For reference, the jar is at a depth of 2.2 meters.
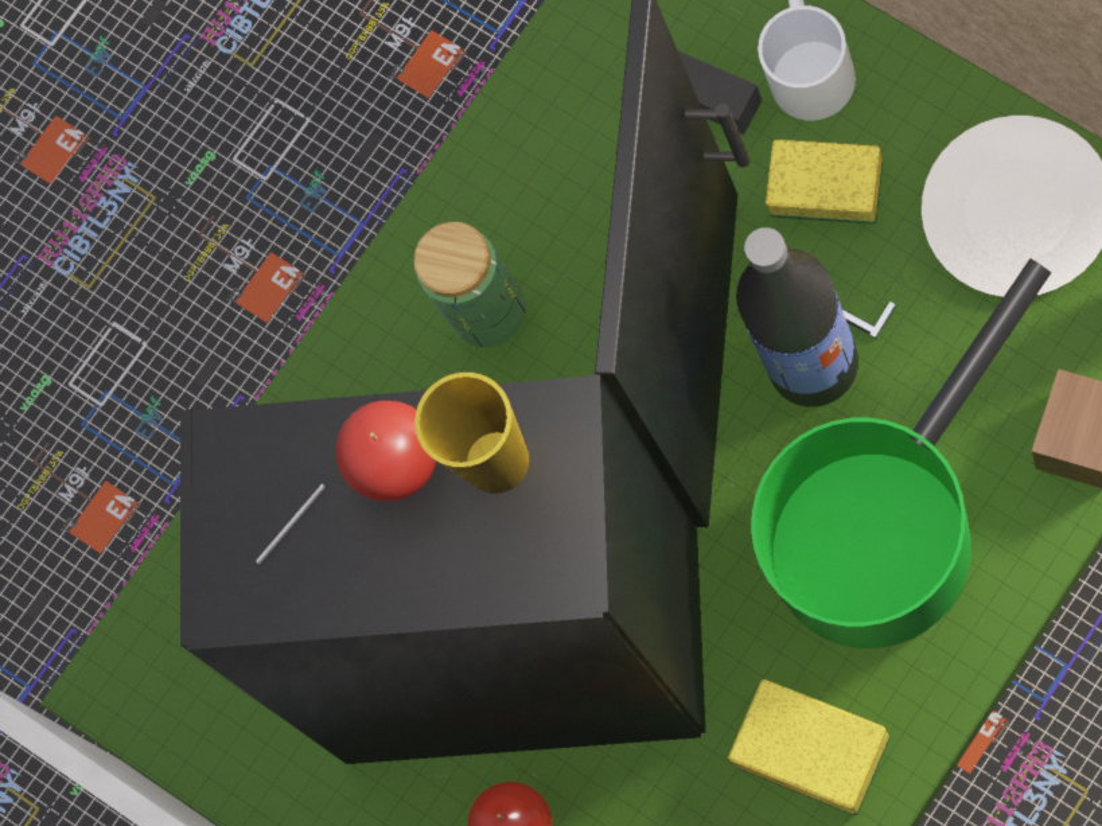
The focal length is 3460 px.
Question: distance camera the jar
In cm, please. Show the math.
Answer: Depth ≈ 220.0 cm (as stated)
There's nothing to calculate: the depth is 220.0 cm.
